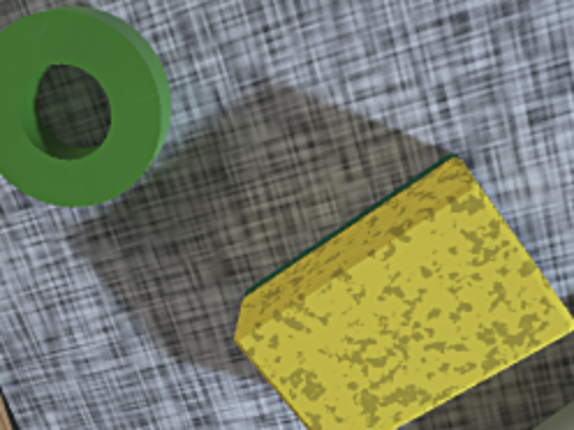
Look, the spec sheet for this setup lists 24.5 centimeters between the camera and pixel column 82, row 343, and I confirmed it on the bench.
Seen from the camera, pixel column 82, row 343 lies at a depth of 24.5 centimeters.
